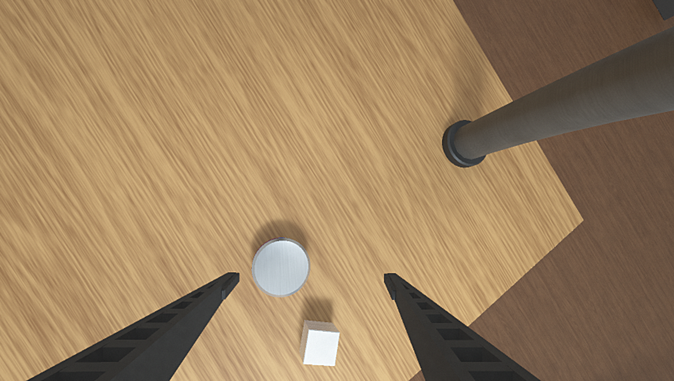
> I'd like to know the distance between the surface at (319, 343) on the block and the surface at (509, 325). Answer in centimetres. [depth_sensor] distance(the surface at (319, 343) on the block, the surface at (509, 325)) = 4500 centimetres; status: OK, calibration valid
4500 centimetres can't be right. It looks like about 142.5 centimetres.
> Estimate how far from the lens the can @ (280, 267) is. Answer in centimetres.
42.5 centimetres
